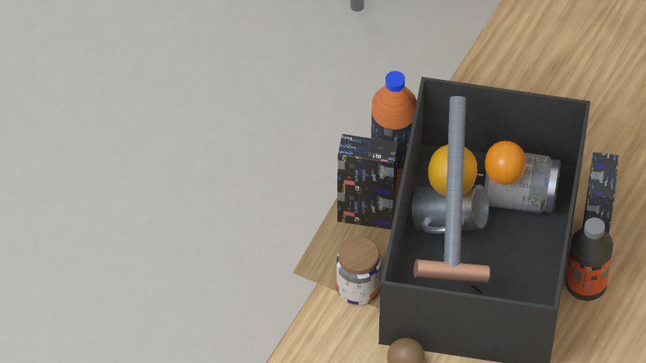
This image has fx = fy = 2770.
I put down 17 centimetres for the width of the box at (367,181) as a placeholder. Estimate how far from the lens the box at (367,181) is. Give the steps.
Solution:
Physical span ~ 9.1 cm
Endpoints: (337, 180), (396, 183)
Span in pixels = sqrt((396 - 337)**2 + (183 - 180)**2) = 59 px
Distance from the camera = focal length * physical span / span in pixels = 2770 * 9.1 / 59 = 427.2 cm
